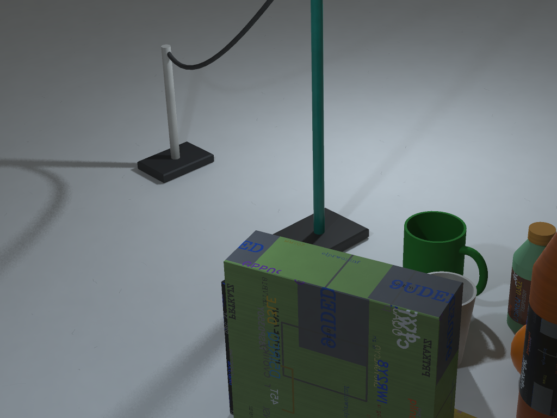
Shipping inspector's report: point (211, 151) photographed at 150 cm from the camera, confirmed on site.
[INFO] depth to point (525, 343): 94.1 cm.
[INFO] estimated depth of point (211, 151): 150 cm.
